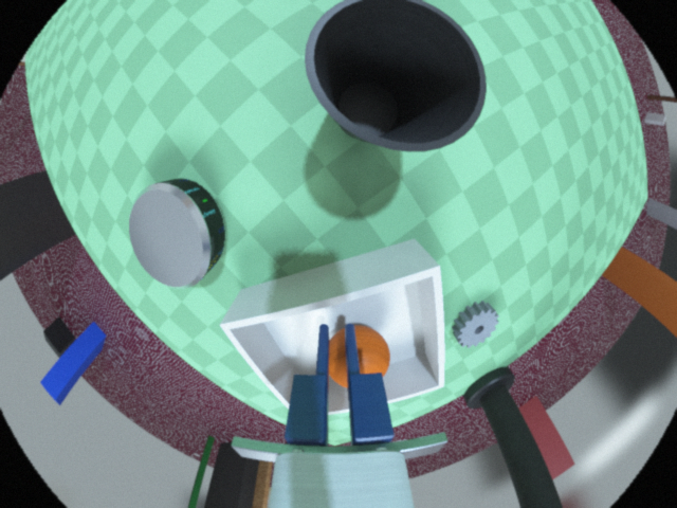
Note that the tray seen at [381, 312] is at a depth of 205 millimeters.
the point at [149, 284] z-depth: 193 millimeters
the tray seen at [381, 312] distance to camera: 205 millimeters
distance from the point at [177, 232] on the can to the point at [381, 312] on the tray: 182 millimeters
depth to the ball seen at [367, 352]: 164 millimeters
